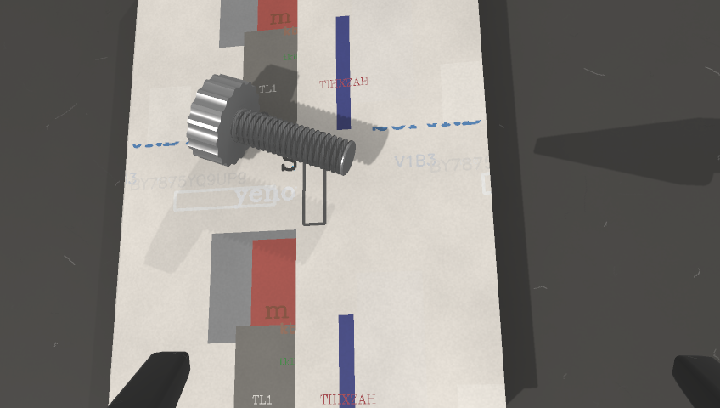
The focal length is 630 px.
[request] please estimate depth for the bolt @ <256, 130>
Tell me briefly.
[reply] I'd say 202 mm.
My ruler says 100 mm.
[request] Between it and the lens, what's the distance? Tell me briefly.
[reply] Depth: 100 mm.
